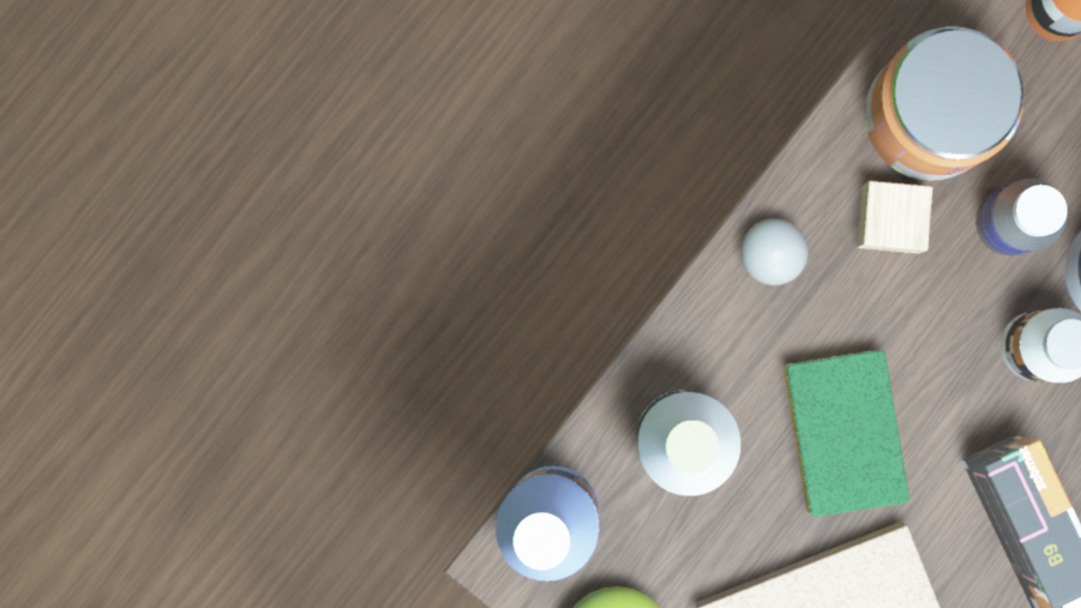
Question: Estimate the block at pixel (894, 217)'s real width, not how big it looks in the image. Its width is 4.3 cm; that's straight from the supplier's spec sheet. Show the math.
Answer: Actual span = 4.3 cm (given)
So the width is 4.3 cm.
